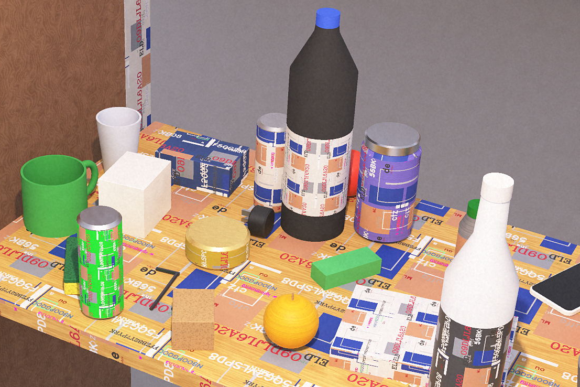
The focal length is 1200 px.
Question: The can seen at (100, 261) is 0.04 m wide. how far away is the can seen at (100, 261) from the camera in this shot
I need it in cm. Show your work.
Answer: Actual size = 4.0 cm (as stated)
Edge pixels: (78, 263), (122, 261)
Size in the image = √((122 - 78)² + (263 - 261)²) = 44 px
Distance = focal length · actual size / size in the image = 1200 · 4.0 / 44 = 109.1 cm
